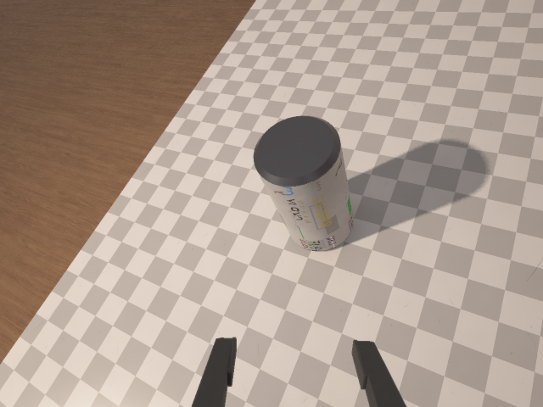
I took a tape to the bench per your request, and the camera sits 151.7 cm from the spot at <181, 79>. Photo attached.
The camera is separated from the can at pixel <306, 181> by 18.6 cm.
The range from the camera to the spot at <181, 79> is 151.7 cm.
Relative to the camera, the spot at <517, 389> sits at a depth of 18.9 cm.
